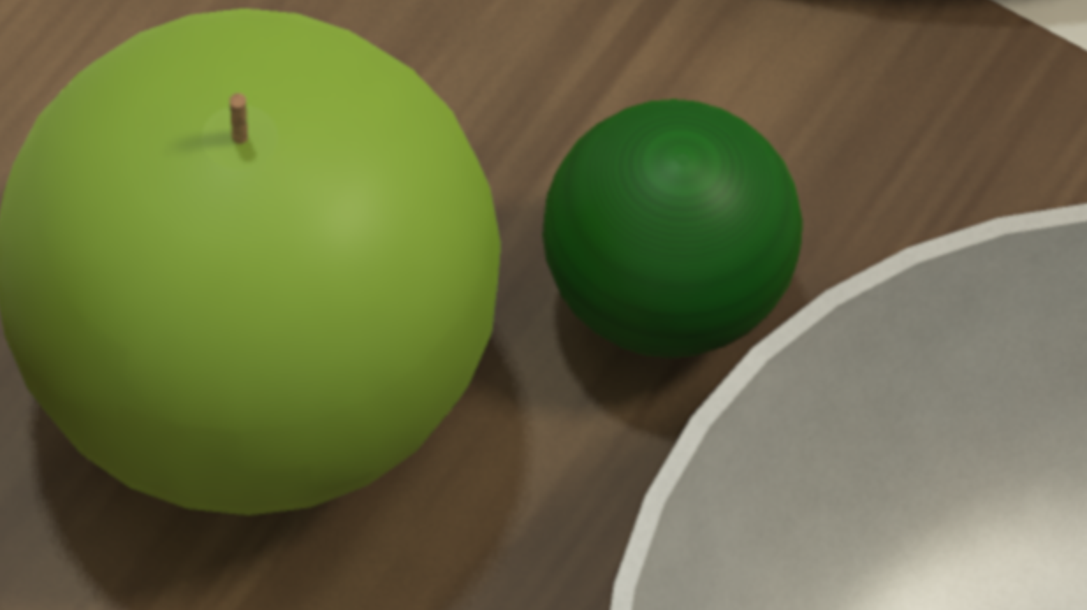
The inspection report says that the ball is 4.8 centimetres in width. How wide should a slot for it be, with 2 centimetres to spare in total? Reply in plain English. That comes to 6.8 centimetres.
